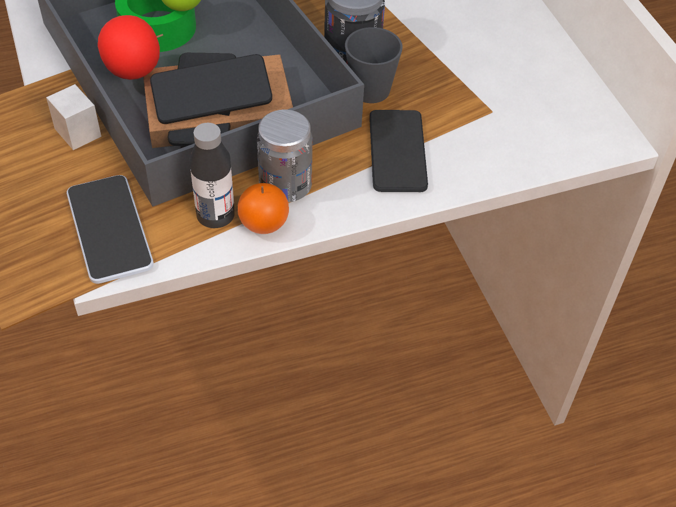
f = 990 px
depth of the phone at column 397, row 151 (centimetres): 129
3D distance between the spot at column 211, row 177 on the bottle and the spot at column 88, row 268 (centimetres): 18
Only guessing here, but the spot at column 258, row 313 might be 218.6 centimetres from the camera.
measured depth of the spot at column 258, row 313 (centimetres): 201.1
